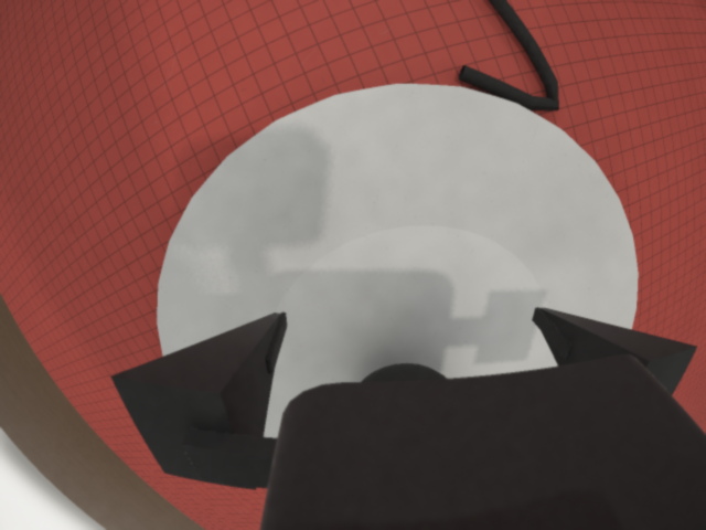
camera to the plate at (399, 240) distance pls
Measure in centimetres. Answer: 13.4 cm
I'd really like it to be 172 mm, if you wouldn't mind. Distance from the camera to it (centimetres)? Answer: 13.4 cm
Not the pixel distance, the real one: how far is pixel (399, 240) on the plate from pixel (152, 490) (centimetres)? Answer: 256.7 cm
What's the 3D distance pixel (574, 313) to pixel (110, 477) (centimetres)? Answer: 288.5 cm
